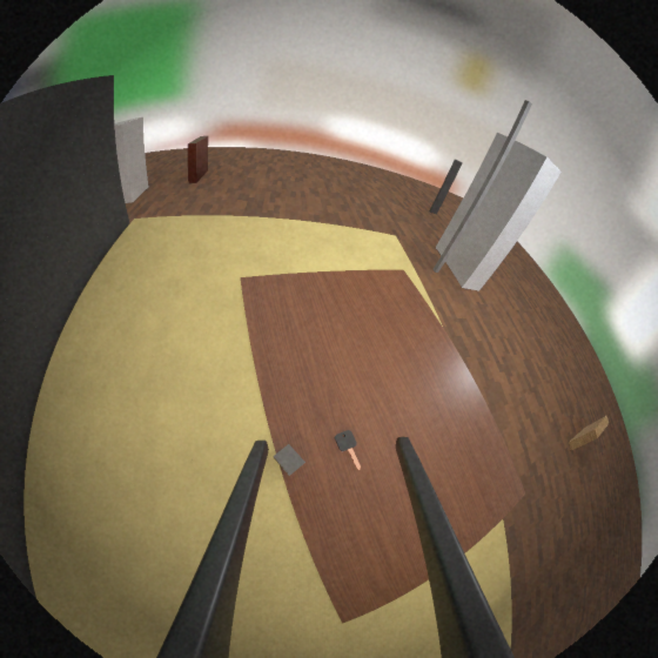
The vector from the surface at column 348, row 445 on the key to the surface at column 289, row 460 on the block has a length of 75 millimetres.
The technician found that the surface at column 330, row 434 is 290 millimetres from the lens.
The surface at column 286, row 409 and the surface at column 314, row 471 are 85 millimetres apart.
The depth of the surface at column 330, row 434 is 290 millimetres.
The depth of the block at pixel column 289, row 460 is 248 millimetres.
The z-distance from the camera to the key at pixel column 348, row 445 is 281 millimetres.
